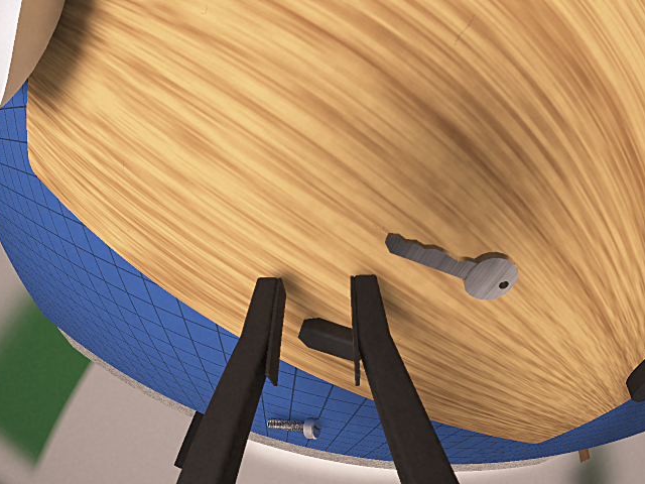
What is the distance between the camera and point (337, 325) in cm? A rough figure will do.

12

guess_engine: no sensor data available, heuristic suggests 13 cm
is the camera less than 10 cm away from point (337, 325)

no

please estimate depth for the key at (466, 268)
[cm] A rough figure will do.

9

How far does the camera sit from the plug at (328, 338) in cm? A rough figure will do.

12

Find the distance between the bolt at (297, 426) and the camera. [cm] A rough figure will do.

21

